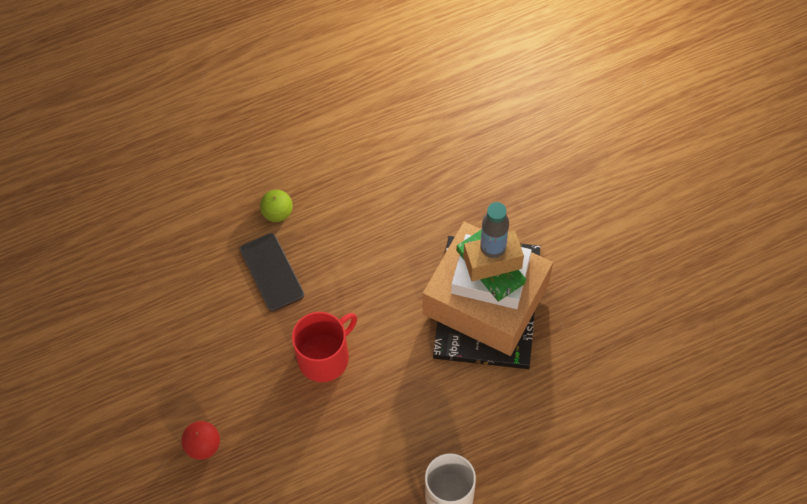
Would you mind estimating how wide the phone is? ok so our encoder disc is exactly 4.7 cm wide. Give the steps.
Depth ~ 230.6 cm
Edges: (254, 280), (288, 263)
Size in pixels = sqrt((288 - 254)**2 + (280 - 263)**2) = 38 px
Focal length ~ 1270 px
True size = depth * size in pixels / focal length = 230.6 * 38 / 1270 = 6.9 cm
